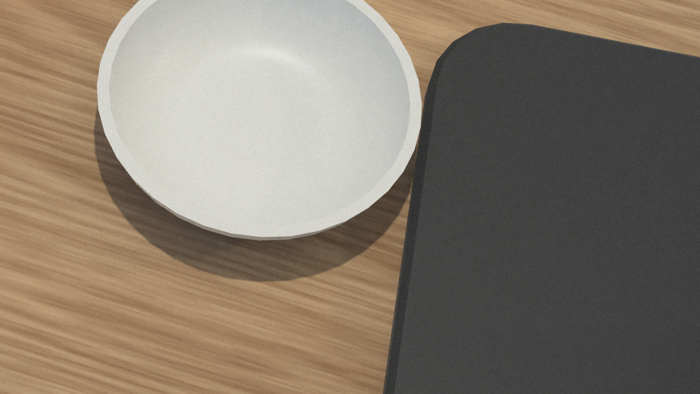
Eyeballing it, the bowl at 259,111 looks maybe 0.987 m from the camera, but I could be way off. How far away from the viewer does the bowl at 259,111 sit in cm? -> 54.6
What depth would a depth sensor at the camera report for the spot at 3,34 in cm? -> 55.2
